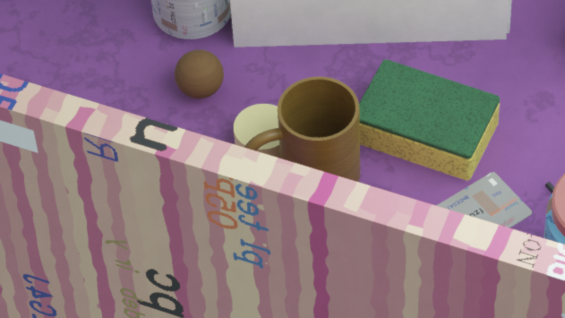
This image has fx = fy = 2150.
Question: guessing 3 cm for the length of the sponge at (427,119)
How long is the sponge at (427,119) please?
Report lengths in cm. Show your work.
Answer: Depth: about 181.6 cm
Edge pixels: (362, 97), (489, 140)
Span in pixels = sqrt((489 - 362)^2 + (140 - 97)^2) = 134 px
Actual span = depth * span in pixels / focal length = 181.6 * 134 / 2150 = 11.3 cm
